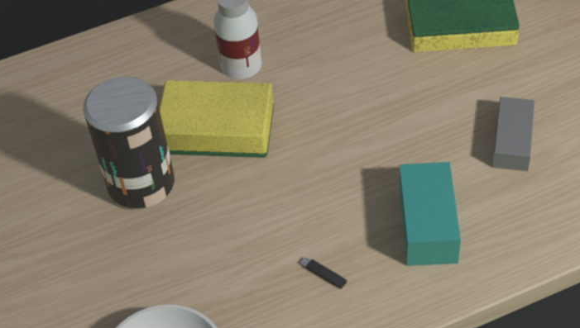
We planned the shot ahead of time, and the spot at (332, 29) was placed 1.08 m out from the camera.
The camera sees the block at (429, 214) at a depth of 0.89 m.
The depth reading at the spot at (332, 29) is 1.08 m.
